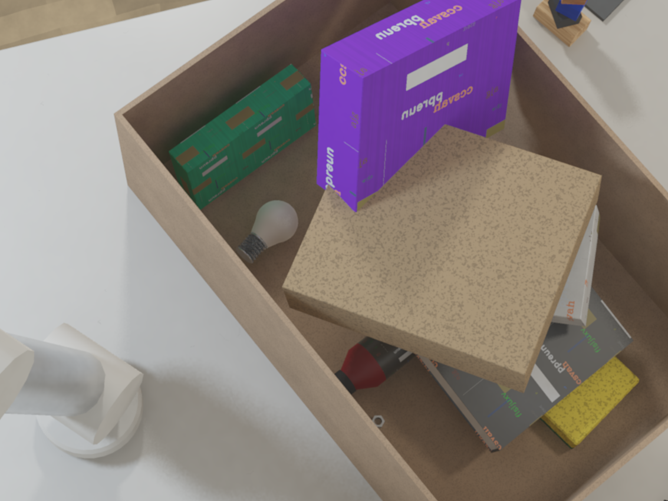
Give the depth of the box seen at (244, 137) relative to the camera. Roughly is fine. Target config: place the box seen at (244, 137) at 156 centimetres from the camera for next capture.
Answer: 172 centimetres.
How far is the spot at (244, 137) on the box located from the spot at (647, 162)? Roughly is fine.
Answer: 49 centimetres.
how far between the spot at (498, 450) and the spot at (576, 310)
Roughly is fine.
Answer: 18 centimetres.
